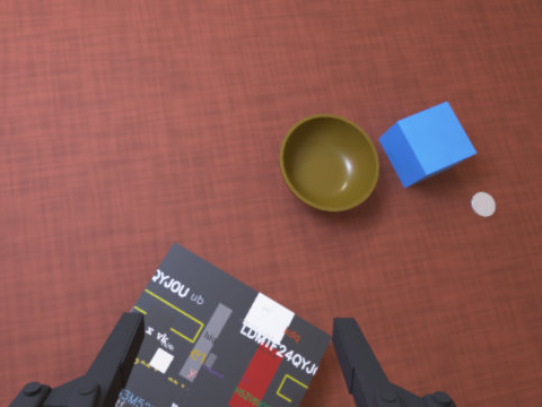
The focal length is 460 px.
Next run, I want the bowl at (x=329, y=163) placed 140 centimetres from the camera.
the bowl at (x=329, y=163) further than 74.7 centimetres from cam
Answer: No.
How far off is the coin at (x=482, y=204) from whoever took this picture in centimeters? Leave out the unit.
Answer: 46
